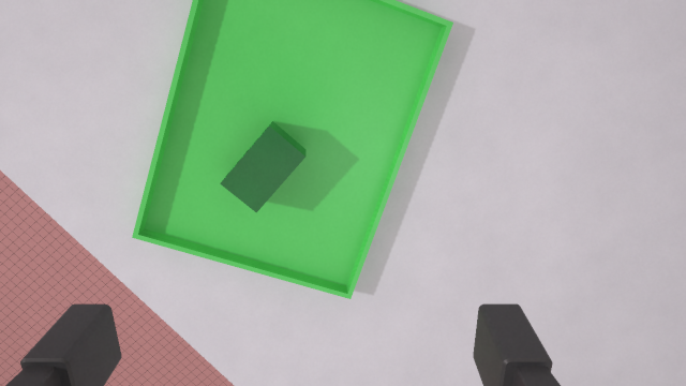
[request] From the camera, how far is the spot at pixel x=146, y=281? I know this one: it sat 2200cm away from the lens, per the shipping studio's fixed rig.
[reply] About 38.3cm, going by the photo. Is 2200cm a typo?
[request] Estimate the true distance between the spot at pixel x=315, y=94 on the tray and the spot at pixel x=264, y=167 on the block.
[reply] Roughly 6.8cm in a straight line.
